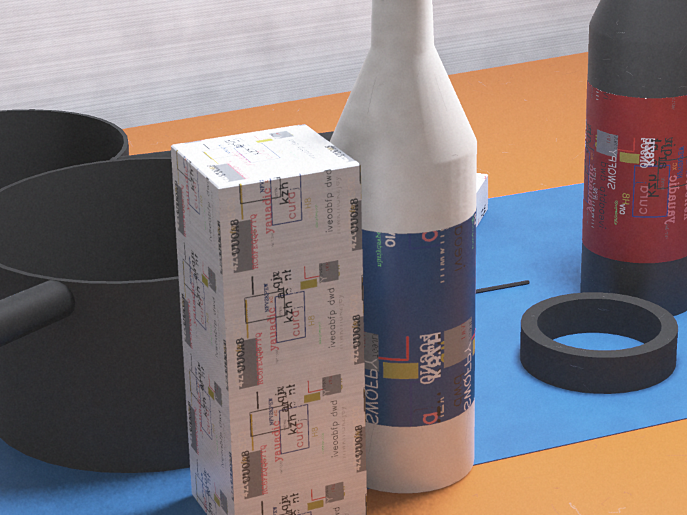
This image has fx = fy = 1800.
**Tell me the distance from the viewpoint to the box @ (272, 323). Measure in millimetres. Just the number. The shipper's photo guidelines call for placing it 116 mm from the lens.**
871

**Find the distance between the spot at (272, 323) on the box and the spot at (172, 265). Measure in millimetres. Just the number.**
291

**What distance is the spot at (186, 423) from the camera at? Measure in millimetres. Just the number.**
984

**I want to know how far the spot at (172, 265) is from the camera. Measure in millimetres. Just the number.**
1151

